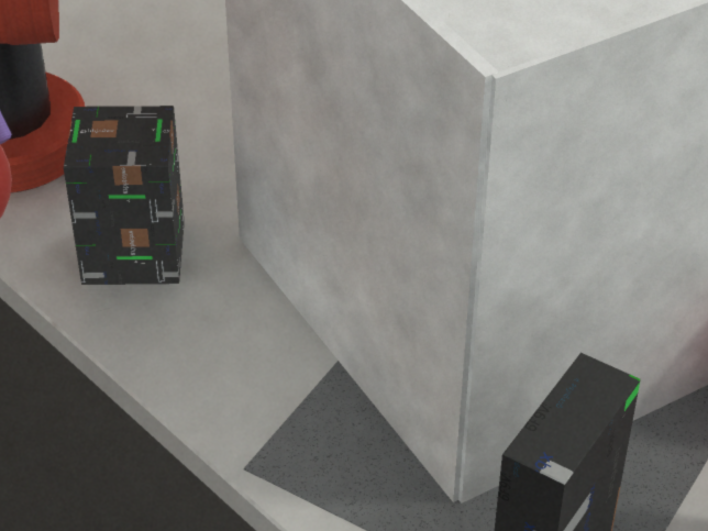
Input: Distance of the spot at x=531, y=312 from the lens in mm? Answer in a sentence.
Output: The spot at x=531, y=312 sits 957 mm from the camera.
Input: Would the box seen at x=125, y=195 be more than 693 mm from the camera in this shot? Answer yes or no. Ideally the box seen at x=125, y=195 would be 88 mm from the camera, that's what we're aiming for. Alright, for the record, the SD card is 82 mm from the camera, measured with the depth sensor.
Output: Yes.
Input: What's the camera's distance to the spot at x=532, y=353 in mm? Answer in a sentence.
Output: The scene depth at the spot at x=532, y=353 is 984 mm.
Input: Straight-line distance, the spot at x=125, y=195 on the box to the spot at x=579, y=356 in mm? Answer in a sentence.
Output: Measured point to point, the spot at x=125, y=195 on the box and the spot at x=579, y=356 are 395 mm apart.
